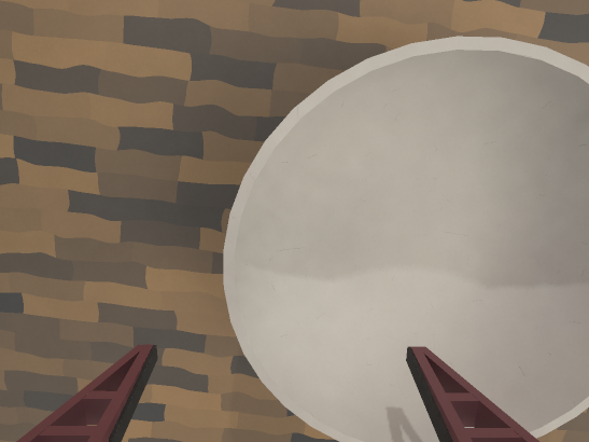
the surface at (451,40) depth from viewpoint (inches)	4.2
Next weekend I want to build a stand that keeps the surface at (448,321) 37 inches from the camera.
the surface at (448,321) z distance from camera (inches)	6.6
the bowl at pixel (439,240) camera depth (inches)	6.3
